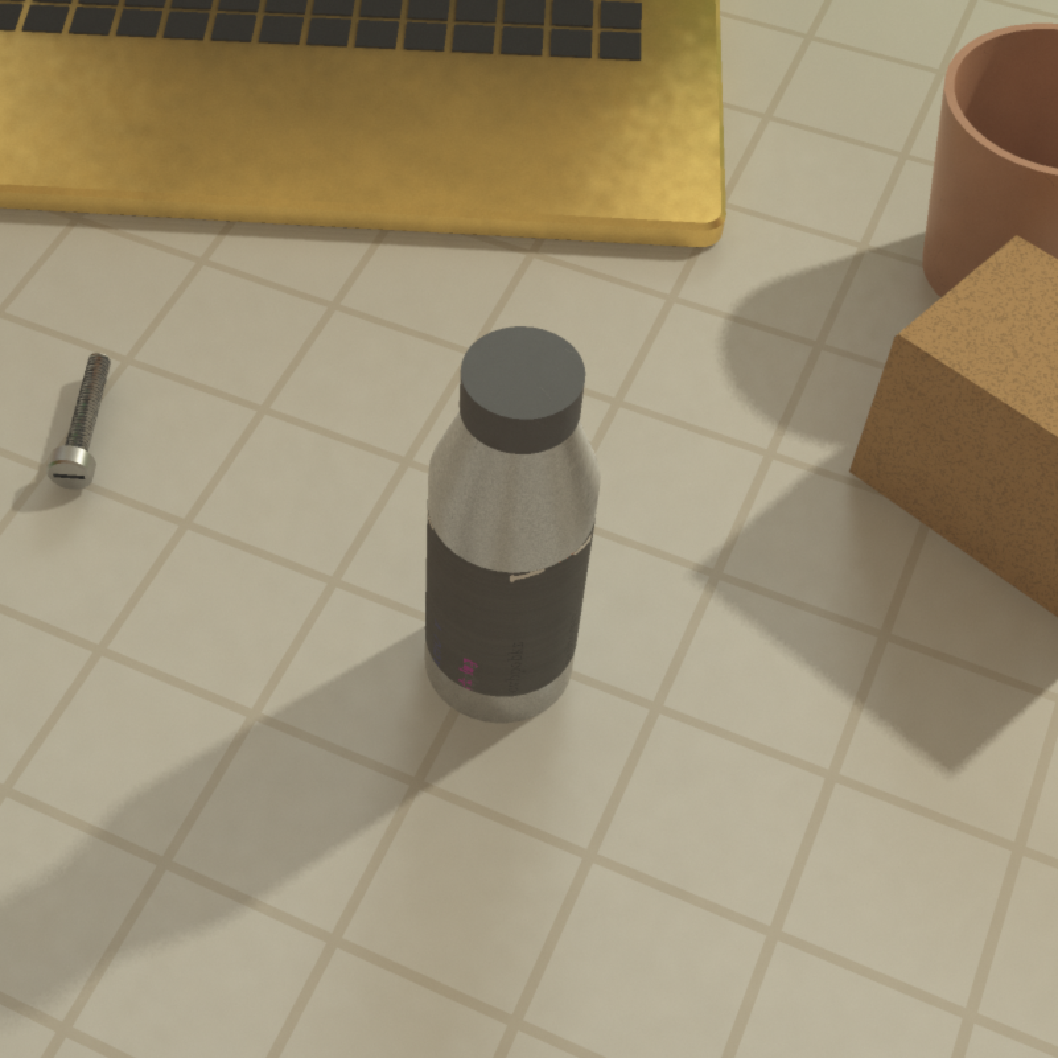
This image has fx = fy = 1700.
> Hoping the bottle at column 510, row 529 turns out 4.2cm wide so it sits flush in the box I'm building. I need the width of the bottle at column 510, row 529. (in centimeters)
About 4.3cm
